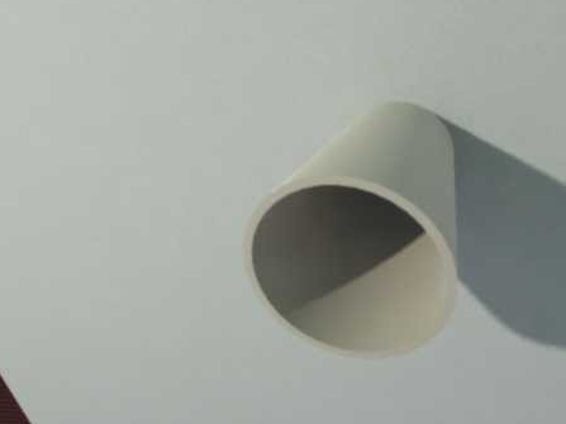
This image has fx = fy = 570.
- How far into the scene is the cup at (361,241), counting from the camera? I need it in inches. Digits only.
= 9.3
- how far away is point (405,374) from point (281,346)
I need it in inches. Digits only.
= 2.8
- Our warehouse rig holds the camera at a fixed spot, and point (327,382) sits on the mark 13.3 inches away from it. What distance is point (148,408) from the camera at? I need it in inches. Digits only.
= 16.3
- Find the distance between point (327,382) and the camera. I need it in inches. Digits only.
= 13.3
